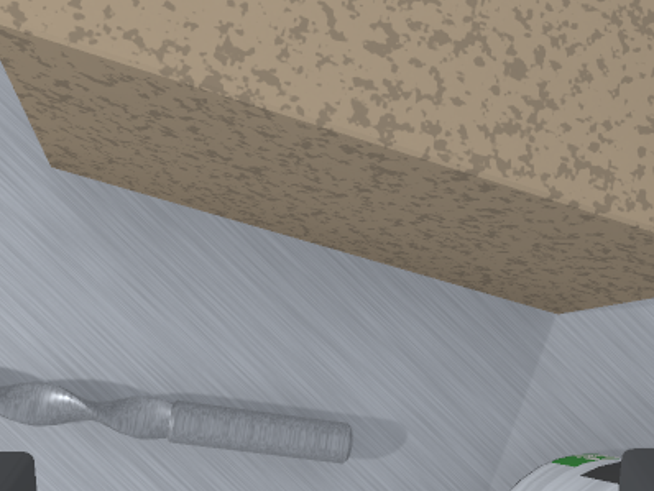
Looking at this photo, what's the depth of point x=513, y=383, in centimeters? 24.3
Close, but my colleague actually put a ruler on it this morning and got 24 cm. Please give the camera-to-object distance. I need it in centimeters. 24
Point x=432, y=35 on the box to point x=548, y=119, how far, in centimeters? 2.7
